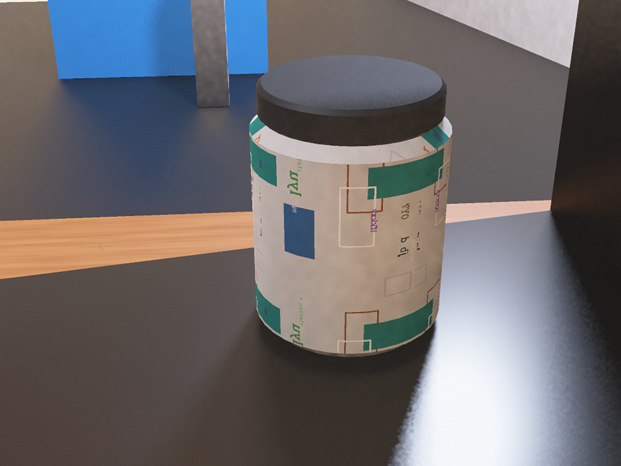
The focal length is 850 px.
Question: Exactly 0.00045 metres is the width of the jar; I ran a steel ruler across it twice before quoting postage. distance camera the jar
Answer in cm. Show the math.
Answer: 0.00045 metres can't be right, so I'll go by the picture.
True size ~ 8.2 cm
Edge pixels: (252, 206), (446, 206)
Apparent size = 446 - 252 = 194 px
Depth = focal length * true size / apparent size = 850 * 8.2 / 194 = 35.9 cm
